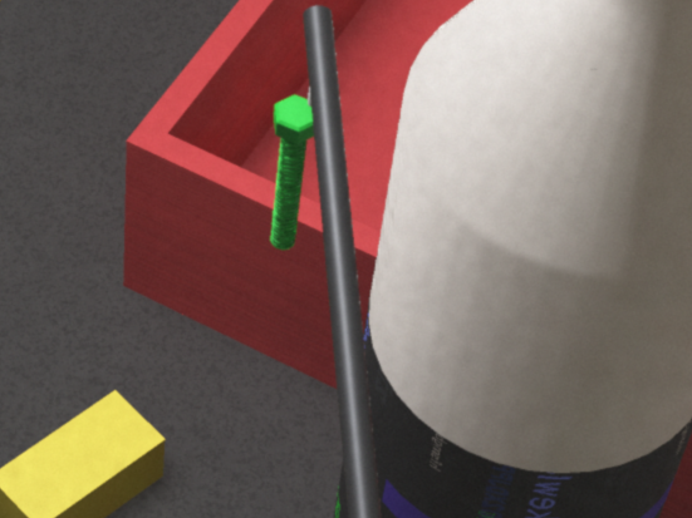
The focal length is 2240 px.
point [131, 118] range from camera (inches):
31.6
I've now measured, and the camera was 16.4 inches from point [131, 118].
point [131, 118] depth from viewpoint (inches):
16.4
